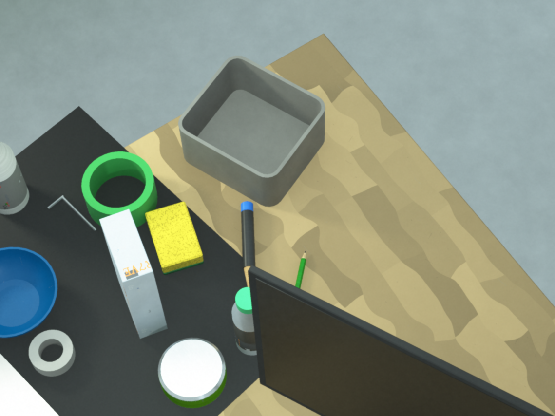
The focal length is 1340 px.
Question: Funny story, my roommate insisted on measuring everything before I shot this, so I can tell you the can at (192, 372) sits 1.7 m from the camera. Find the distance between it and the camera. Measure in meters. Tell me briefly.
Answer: The camera is 1.7 m from the can at (192, 372).

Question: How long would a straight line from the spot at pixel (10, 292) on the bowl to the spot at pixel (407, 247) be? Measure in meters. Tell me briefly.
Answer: Straight line: 0.5 m.

